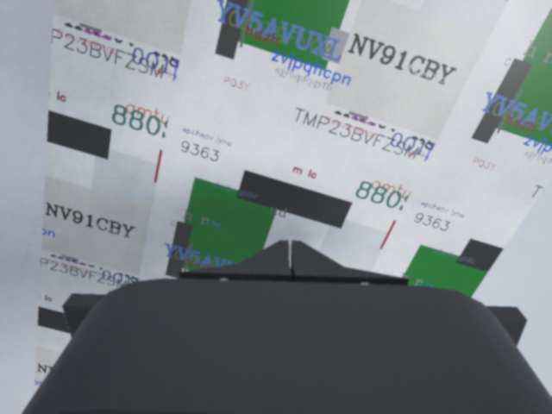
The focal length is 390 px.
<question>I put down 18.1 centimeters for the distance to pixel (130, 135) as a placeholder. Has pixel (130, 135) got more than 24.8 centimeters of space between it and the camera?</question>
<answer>no</answer>
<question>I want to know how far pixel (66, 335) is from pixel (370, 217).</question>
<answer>About 17.6 centimeters.</answer>
